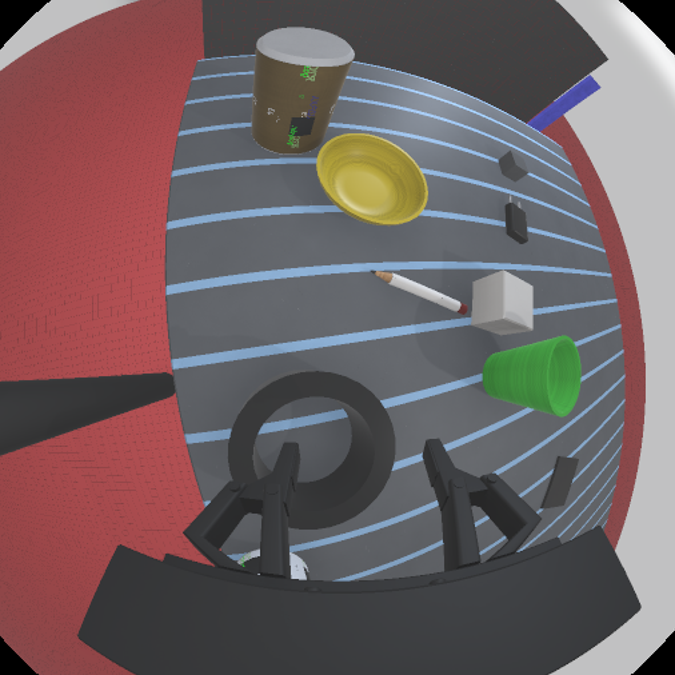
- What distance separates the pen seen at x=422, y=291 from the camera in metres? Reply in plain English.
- Measured from the camera, the pen seen at x=422, y=291 is 0.23 m away.
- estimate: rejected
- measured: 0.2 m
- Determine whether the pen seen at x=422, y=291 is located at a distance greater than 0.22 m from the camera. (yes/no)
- No
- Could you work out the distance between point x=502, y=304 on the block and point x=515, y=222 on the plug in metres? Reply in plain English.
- Going straight from point x=502, y=304 on the block to point x=515, y=222 on the plug covers 0.13 m.
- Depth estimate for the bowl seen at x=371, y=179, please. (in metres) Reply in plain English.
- The z-distance from the camera to the bowl seen at x=371, y=179 is 0.21 m.
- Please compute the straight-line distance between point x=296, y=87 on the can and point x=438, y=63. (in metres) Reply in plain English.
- The straight-line distance between point x=296, y=87 on the can and point x=438, y=63 is 0.44 m.
